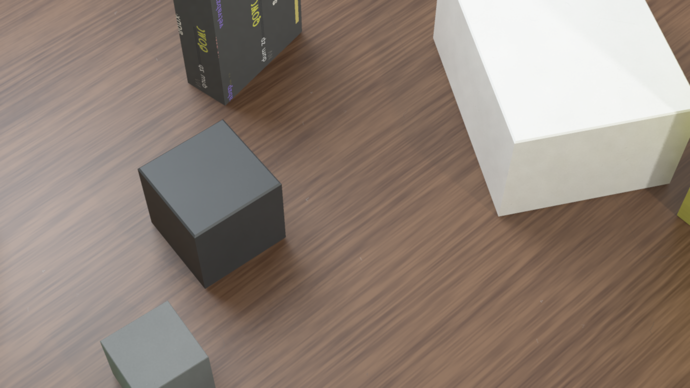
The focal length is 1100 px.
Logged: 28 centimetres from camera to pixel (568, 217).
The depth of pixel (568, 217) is 28 centimetres.
